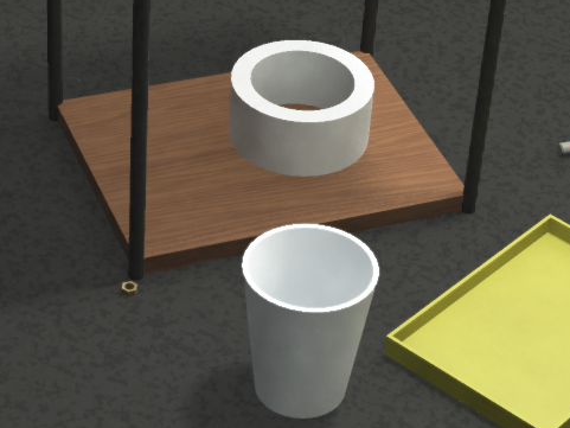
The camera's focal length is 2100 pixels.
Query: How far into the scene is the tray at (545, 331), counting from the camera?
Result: 1.41 m
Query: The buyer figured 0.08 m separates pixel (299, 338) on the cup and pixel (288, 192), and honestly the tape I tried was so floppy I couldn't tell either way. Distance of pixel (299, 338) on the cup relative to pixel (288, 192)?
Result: 0.23 m
